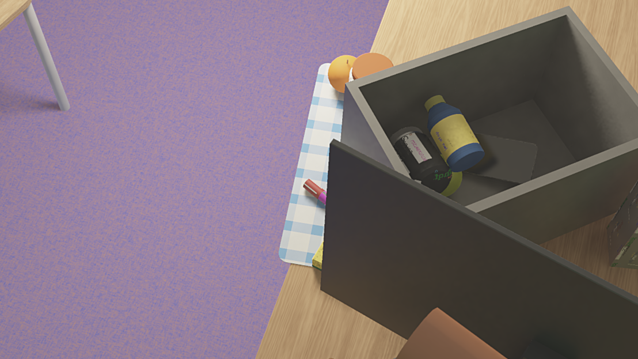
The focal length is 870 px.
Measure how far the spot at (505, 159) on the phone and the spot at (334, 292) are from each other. Looks like 0.384 m.
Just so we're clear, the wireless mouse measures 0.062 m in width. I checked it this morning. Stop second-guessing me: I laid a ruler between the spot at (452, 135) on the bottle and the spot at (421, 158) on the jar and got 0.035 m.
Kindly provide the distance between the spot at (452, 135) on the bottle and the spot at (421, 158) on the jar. I get 0.035 m.
